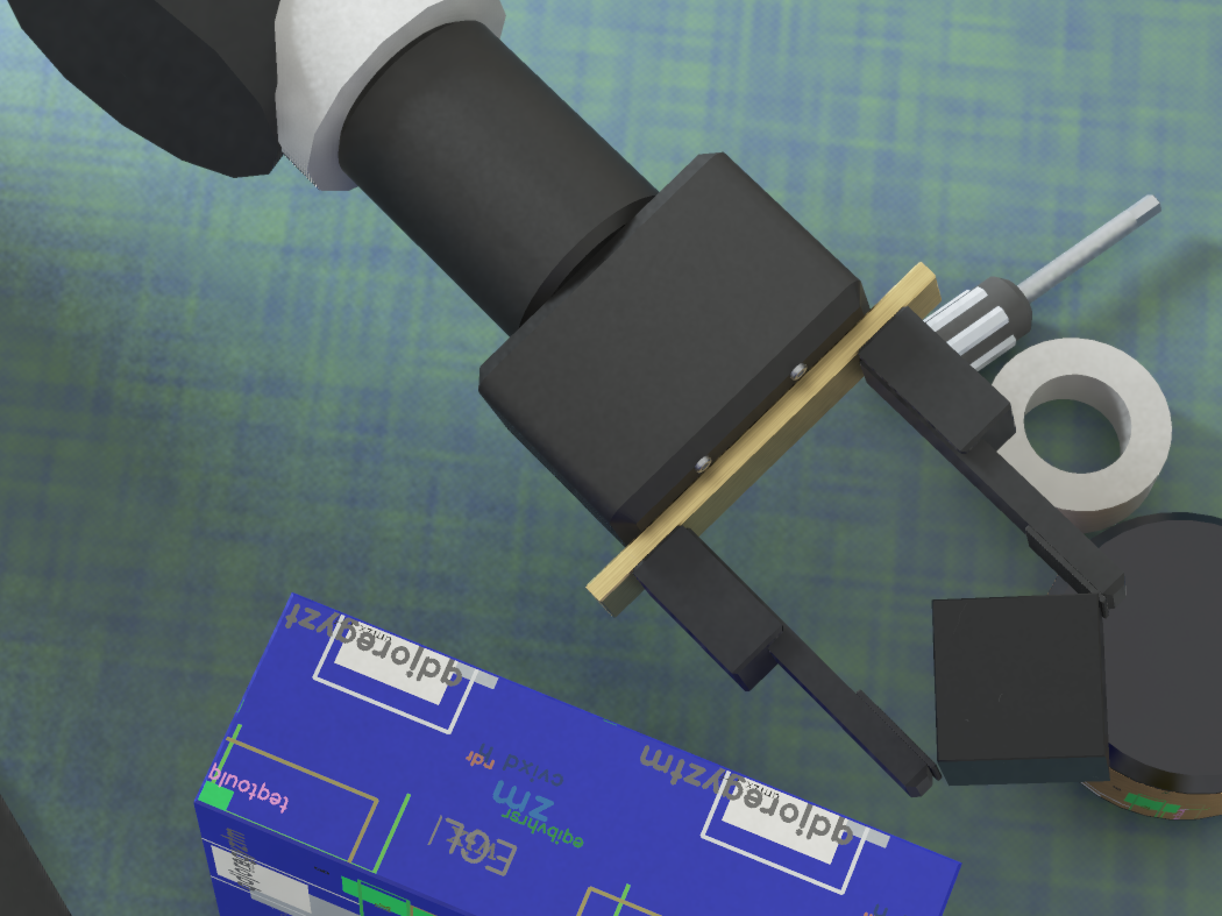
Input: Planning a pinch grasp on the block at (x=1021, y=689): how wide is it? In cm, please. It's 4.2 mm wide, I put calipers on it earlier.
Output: I think there's been a mix-up: it looks like 4.2cm, not 4.2 mm.
